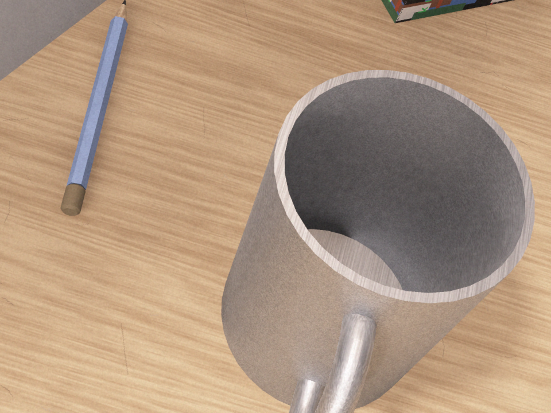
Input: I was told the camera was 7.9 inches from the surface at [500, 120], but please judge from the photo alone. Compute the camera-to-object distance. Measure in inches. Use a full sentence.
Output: The surface at [500, 120] has a depth from the camera of 16 inches.
